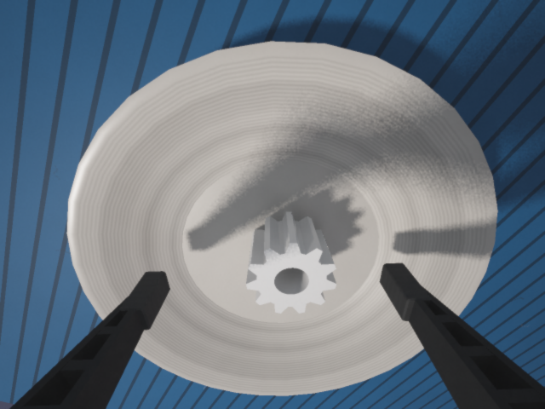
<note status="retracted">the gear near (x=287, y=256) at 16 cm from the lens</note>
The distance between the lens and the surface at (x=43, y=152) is 9.2 cm.
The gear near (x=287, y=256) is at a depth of 8 cm.
